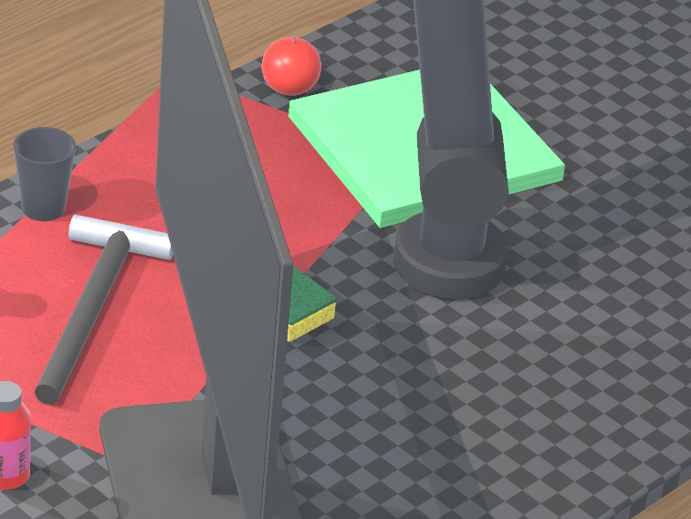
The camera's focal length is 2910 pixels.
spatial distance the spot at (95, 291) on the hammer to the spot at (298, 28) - 1.63 metres
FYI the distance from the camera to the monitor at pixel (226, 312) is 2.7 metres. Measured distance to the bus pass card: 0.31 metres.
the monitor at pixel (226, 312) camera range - 2.7 metres
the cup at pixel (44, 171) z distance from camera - 3.22 metres
